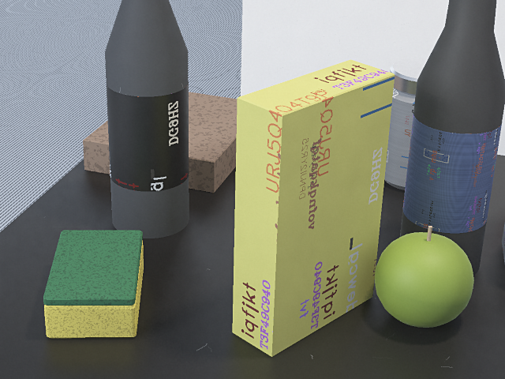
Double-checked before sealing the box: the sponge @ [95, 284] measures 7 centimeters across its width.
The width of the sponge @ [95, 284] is 7 centimeters.
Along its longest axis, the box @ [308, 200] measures 20 centimeters.
